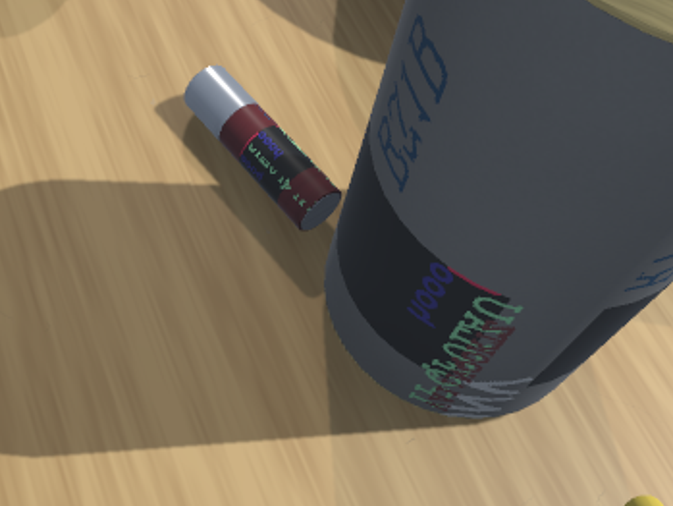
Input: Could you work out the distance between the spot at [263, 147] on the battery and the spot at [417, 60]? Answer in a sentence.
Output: In the real scene, the spot at [263, 147] on the battery and the spot at [417, 60] are separated by 3.5 in, point to point.
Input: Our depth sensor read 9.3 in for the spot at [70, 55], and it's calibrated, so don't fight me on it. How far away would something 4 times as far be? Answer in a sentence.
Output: It works out to 37.2 in.
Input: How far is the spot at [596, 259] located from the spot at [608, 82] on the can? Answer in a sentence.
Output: From the spot at [608, 82] on the can to the spot at [596, 259] it is 1.5 in.
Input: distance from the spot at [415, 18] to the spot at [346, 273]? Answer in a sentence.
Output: The 3D distance between the spot at [415, 18] and the spot at [346, 273] comes to 2.7 in.
